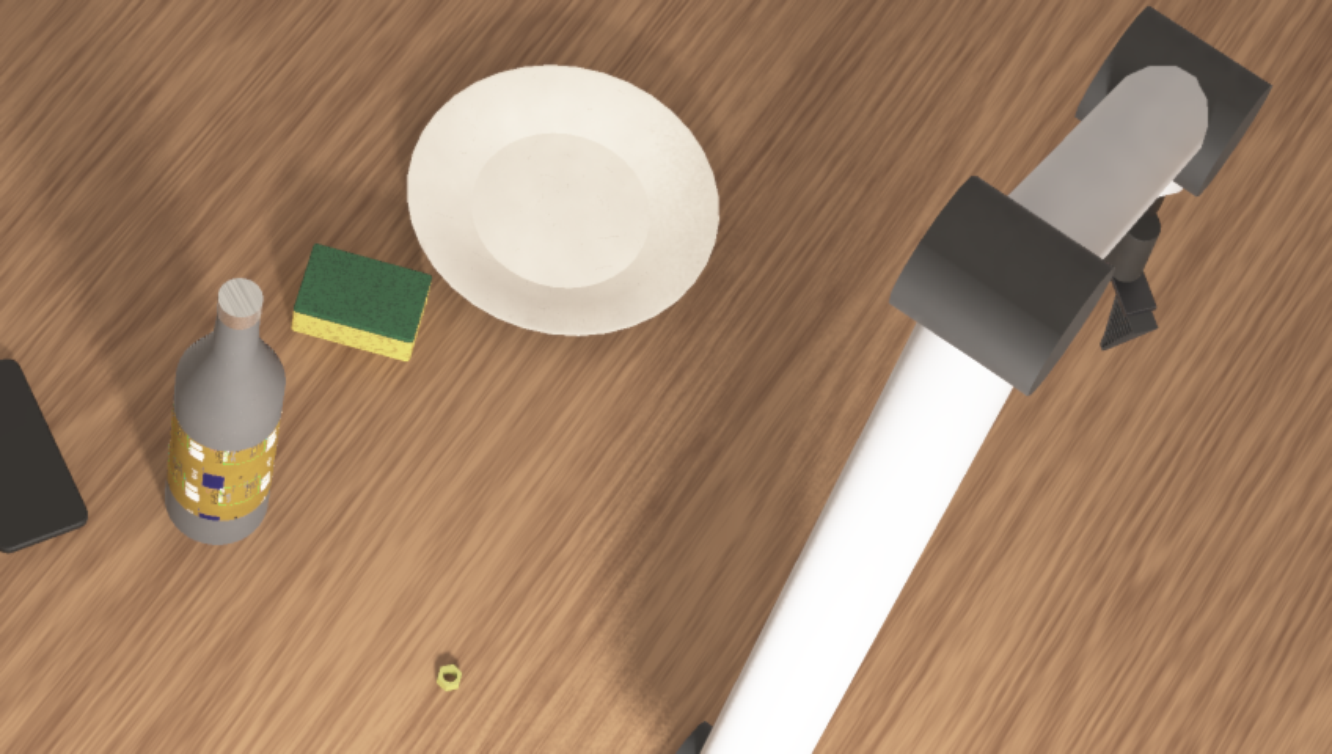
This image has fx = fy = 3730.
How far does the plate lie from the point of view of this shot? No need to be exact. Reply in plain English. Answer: It's roughly 2.9 m from the lens.
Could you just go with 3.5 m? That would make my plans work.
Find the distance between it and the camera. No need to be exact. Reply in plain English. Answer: Depth: 2.9 m.
